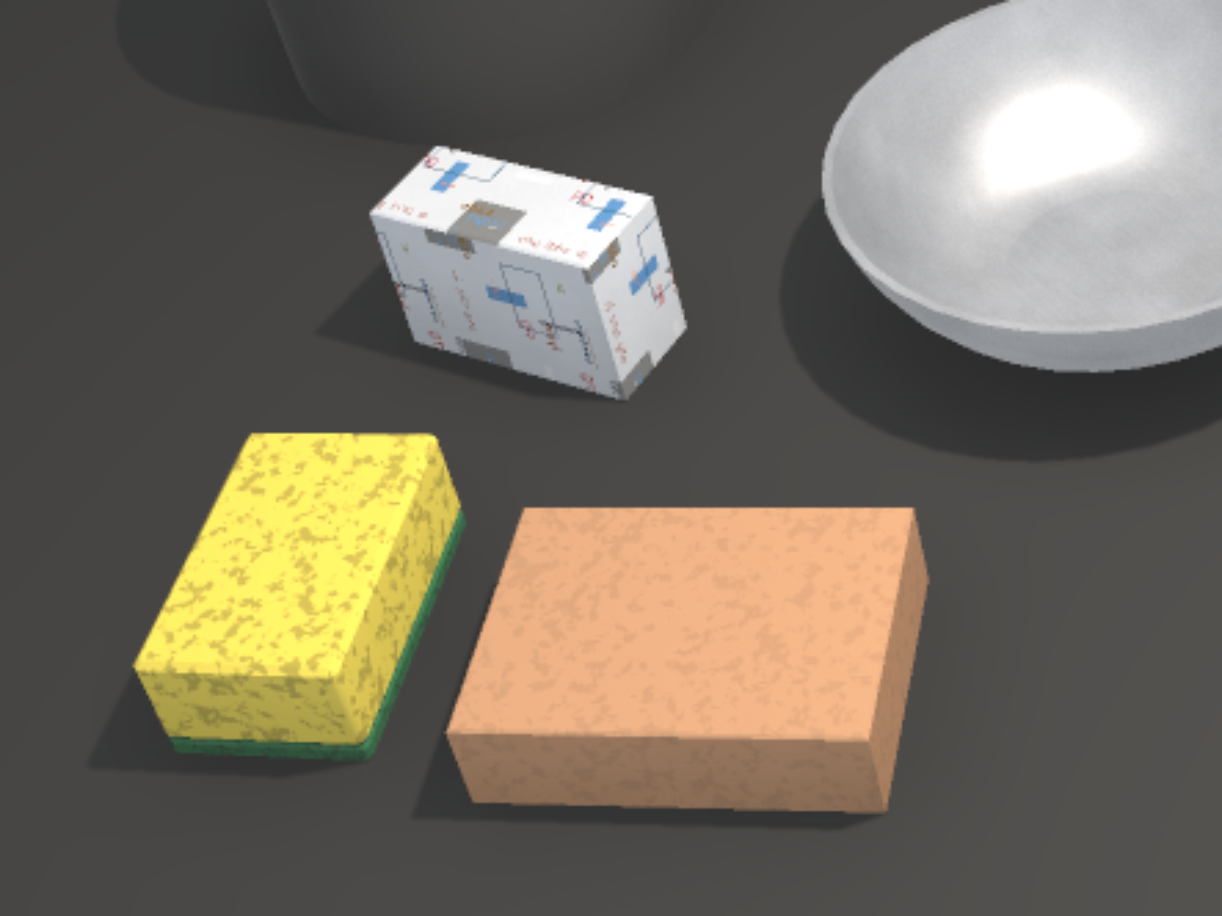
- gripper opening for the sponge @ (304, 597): 68 millimetres.
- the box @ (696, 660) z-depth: 698 millimetres.
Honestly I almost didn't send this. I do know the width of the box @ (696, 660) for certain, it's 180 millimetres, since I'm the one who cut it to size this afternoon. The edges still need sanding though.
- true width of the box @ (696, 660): 180 millimetres.
